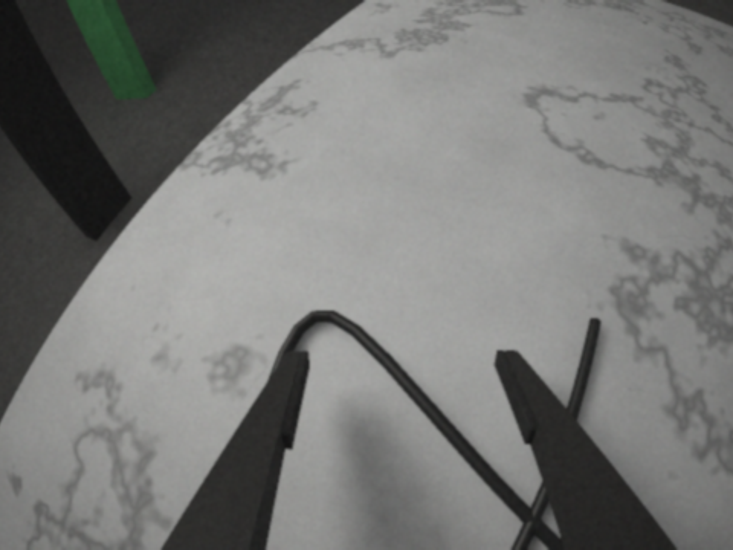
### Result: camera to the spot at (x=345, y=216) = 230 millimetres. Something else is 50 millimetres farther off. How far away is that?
280 millimetres

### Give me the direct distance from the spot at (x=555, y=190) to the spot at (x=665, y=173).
approx. 94 millimetres

